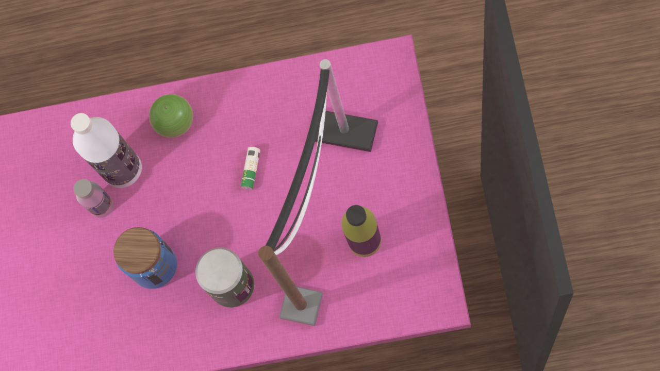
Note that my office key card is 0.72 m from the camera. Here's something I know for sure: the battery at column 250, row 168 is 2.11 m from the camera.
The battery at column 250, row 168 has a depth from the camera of 2.11 m.
